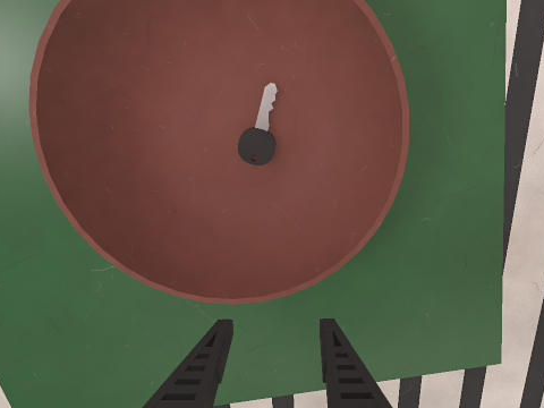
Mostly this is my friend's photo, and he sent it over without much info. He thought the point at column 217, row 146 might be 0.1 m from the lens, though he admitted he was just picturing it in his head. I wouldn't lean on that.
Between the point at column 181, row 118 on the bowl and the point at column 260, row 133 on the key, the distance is 0.042 m.
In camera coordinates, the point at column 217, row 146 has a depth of 0.218 m.
